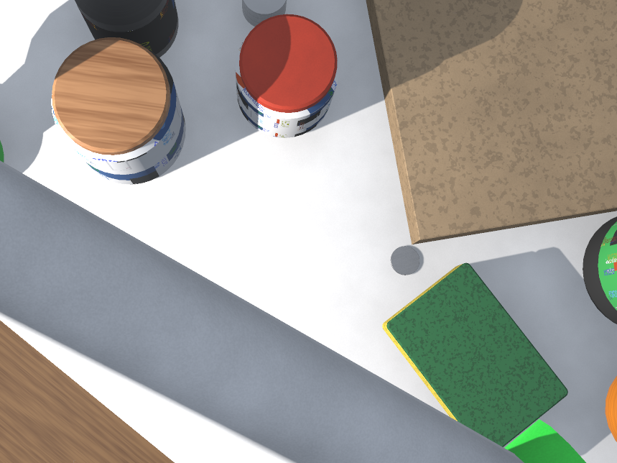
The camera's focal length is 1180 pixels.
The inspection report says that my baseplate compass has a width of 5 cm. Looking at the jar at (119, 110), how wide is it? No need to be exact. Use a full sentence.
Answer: Width-wise, the jar at (119, 110) comes in at 8 cm.
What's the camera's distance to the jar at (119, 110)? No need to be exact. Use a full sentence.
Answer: The jar at (119, 110) has a depth from the camera of 76 cm.
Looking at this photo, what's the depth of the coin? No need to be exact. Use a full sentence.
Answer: The coin has a depth from the camera of 88 cm.
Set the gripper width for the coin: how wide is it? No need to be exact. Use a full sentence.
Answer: The coin measures 2 cm across.
